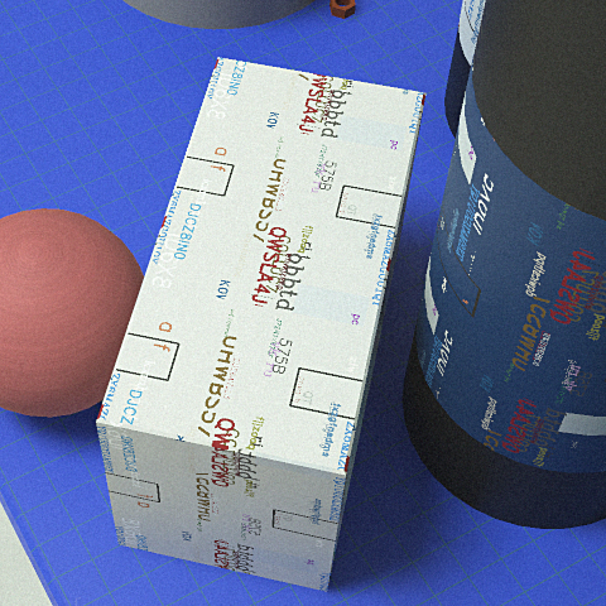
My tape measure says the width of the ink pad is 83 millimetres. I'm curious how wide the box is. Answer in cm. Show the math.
Depth ≈ 36.1 cm
Edge pixels: (139, 293), (378, 342)
Span in pixels = sqrt((378 - 139)^2 + (342 - 293)^2) = 244 px
Focal length ≈ 1310 px
Physical span = depth * span in pixels / focal length = 36.1 * 244 / 1310 = 6.7 cm
